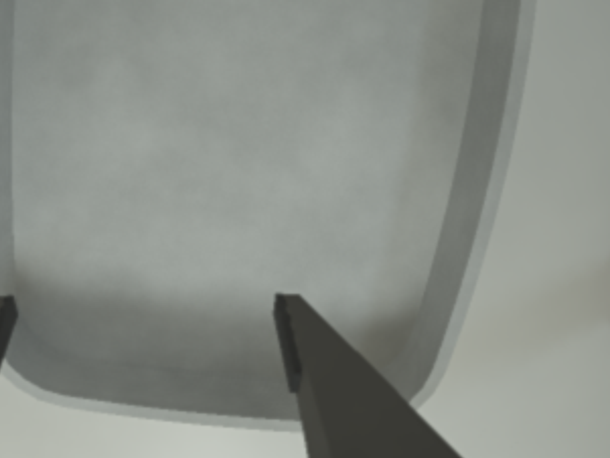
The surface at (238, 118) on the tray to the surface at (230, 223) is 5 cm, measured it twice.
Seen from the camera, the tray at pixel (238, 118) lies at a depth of 23.8 cm.
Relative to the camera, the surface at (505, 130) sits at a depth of 22 cm.
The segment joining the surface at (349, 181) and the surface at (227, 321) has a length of 9.3 cm.
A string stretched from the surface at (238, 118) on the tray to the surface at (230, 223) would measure 5 cm.
